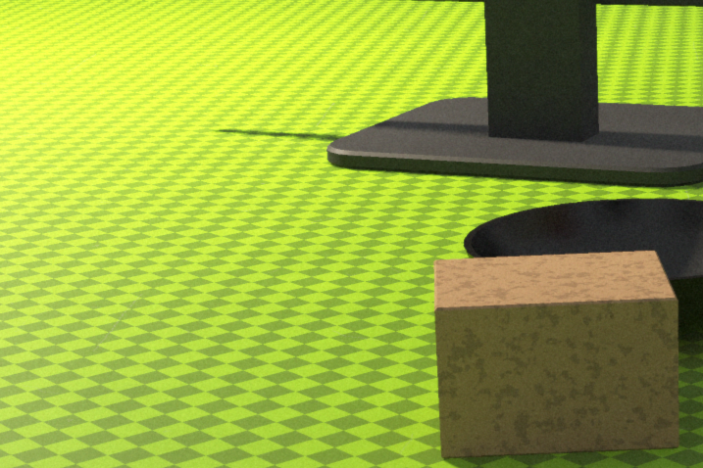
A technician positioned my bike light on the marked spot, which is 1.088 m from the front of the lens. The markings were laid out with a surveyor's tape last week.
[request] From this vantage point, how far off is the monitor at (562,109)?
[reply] Around 1.072 m.
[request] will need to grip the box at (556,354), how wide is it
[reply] Around 0.076 m.
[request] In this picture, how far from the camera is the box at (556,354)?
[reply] Around 0.63 m.
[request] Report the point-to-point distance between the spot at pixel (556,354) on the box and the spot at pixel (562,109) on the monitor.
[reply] Around 0.462 m.
